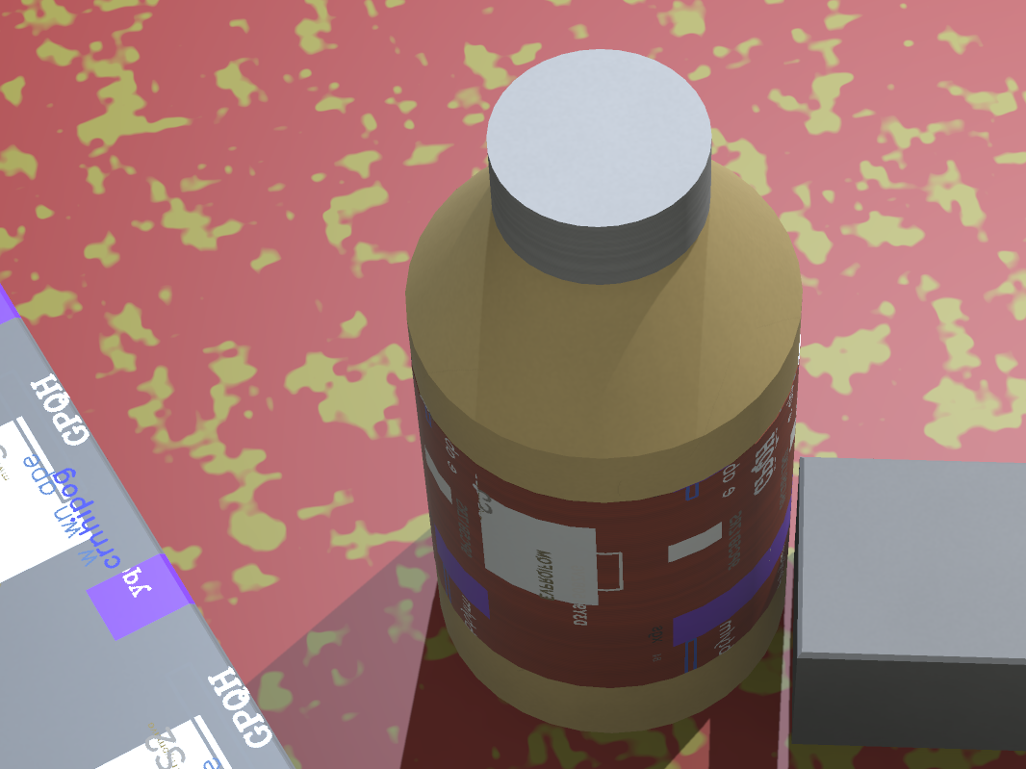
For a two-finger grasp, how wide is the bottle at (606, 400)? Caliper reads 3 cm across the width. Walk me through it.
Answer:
Physical size ≈ 3.0 cm (given)
No estimate is needed, so the answer is 3.0 cm.
